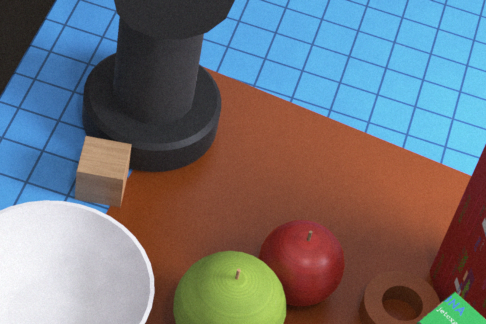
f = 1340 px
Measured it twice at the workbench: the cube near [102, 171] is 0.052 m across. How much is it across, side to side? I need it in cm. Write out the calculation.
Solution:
Actual span: about 5.2 cm (as stated)
There's nothing to calculate: the width is 5.2 cm.
